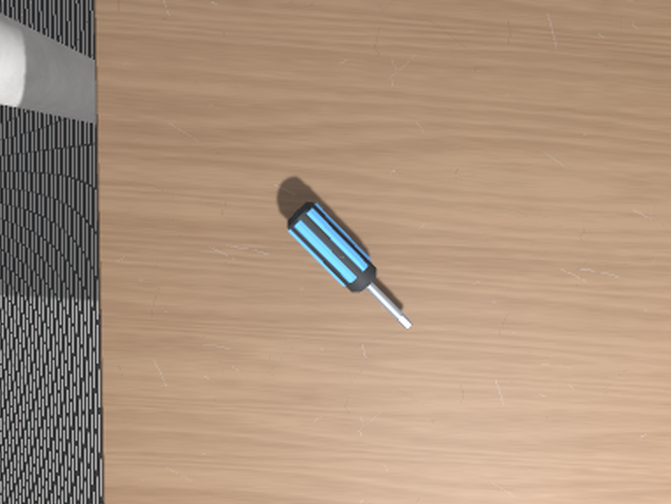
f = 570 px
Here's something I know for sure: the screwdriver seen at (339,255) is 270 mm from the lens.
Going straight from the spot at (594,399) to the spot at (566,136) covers 141 mm.
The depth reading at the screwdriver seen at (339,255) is 270 mm.
